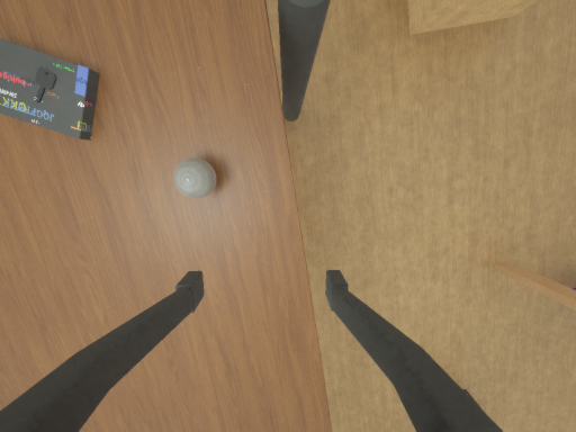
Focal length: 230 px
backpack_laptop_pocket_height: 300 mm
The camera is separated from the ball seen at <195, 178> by 356 mm.
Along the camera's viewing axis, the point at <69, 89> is 365 mm out.
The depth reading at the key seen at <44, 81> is 360 mm.
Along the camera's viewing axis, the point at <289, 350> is 499 mm out.
